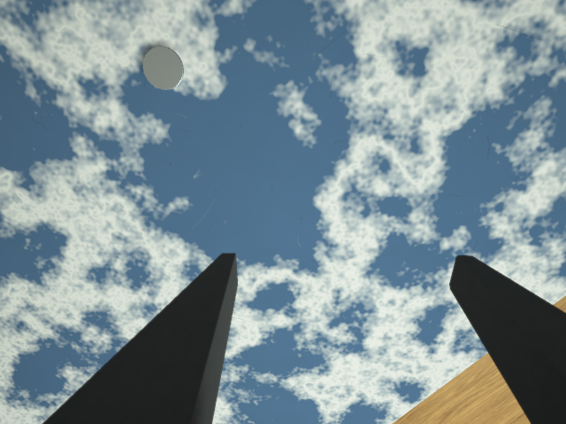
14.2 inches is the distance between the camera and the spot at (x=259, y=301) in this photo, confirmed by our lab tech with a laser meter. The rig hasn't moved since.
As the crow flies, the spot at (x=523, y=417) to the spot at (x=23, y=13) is 98.9 inches.
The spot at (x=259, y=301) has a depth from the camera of 14.2 inches.
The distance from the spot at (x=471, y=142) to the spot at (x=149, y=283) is 12.6 inches.
